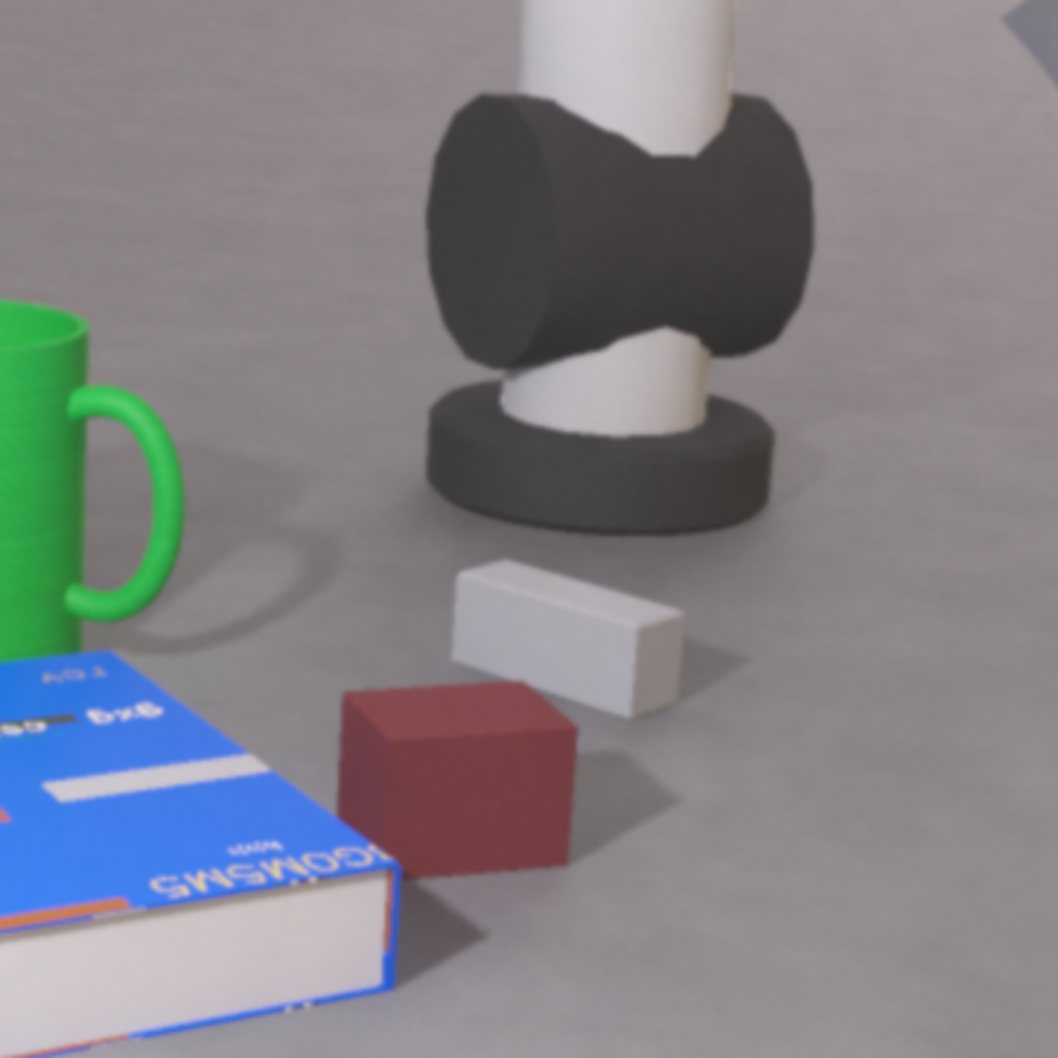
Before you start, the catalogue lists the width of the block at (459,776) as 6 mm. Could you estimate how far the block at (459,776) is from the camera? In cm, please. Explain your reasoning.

6 mm can't be right, so I'll go by the picture.
True size ≈ 6.4 cm
Edge pixels: (340, 787), (573, 773)
Size in the image = √((573 − 340)² + (787 − 773)²) = 233 px
Focal length ≈ 2610 px
Depth = focal length × true size / size in the image = 2610 × 6.4 / 233 = 71.7 cm
